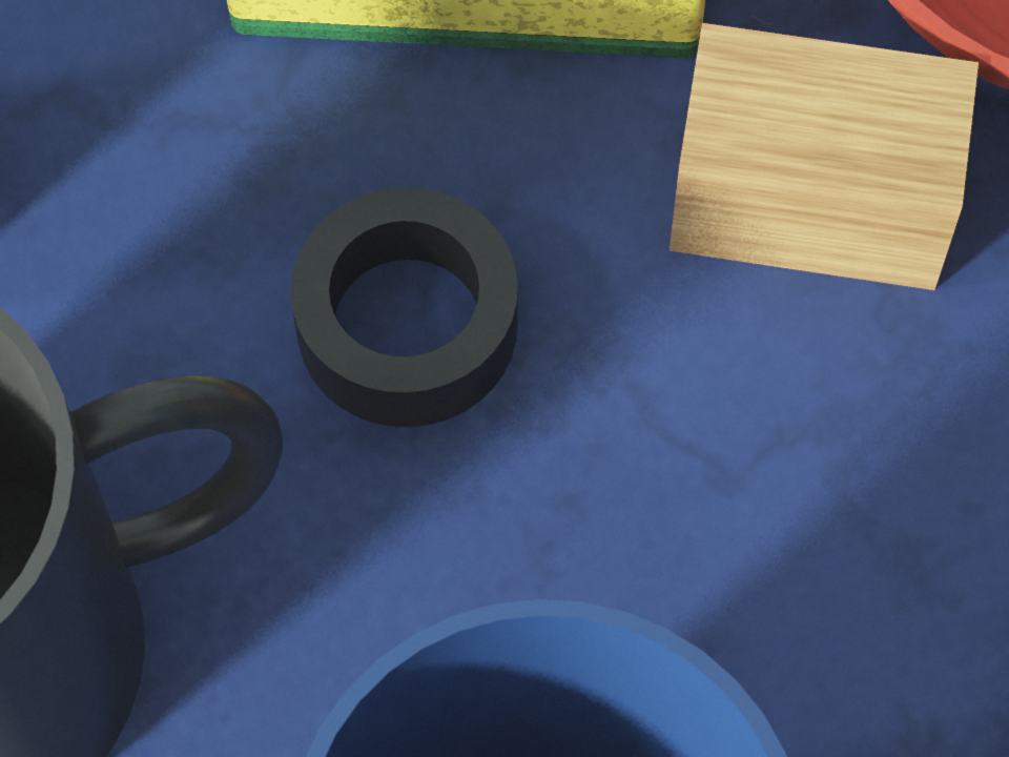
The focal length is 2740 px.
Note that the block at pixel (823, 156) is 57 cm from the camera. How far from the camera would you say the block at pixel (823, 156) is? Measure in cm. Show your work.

Distance from the camera = 57.0 cm (given)
No estimate is needed, so the answer is 57.0 cm.
